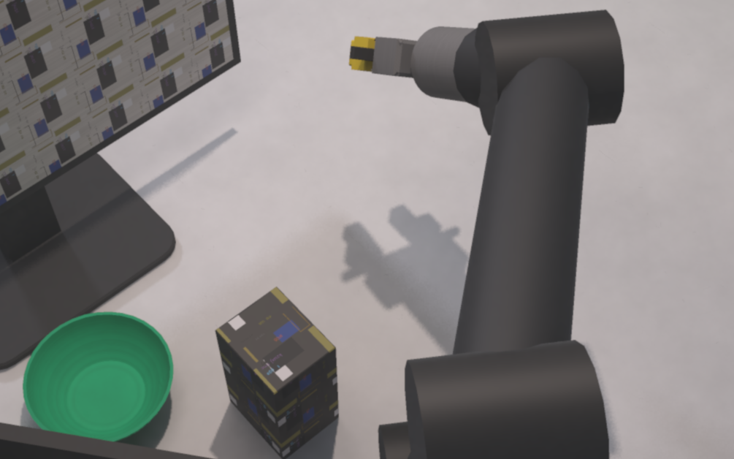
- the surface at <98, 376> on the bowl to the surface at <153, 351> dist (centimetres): 5.7
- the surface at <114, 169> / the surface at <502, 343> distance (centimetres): 69.4
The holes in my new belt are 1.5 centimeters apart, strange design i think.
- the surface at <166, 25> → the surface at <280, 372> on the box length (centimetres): 33.8
